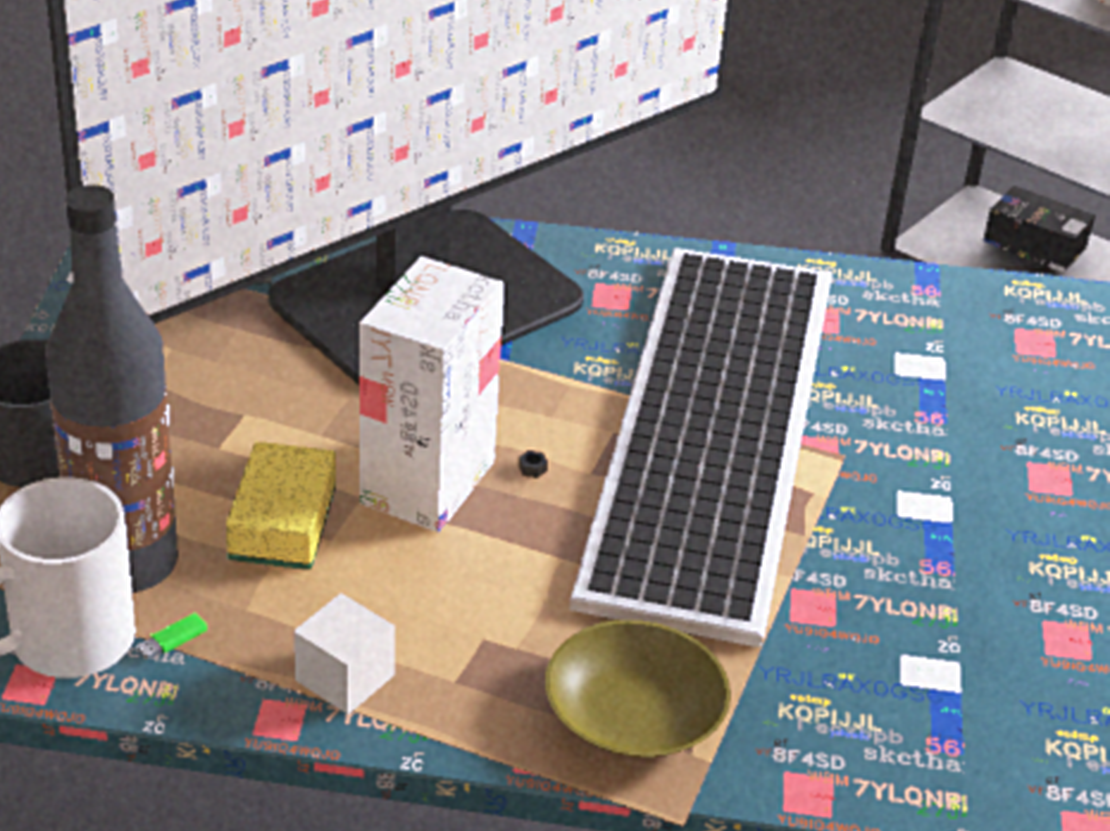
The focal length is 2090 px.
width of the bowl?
0.12 metres.

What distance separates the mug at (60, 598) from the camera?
1.33 metres.

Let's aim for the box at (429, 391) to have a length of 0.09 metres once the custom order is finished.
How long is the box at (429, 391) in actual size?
0.19 metres.

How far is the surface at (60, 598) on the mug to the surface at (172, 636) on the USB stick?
0.1 metres.

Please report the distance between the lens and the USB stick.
1.39 metres.

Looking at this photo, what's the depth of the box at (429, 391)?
1.41 metres.

